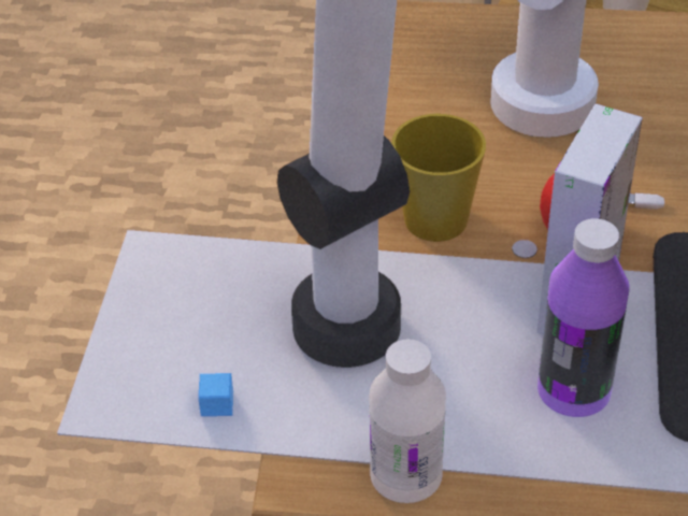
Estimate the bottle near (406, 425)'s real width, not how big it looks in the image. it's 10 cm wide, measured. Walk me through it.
True size ~ 10.0 cm (given)
So the width is 10.0 cm.
